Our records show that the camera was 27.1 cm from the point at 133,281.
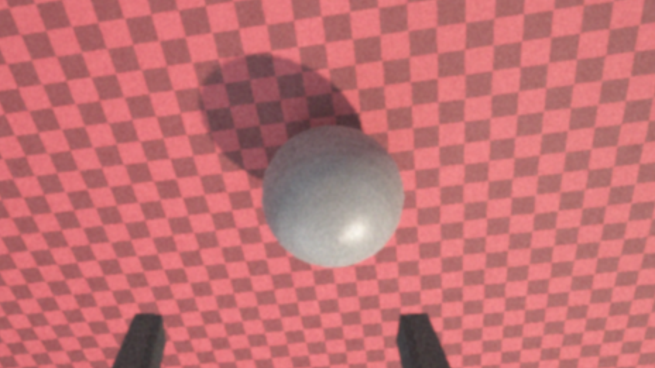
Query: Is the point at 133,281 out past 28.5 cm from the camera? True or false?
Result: False
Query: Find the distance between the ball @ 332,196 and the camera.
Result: Roughly 18.9 cm
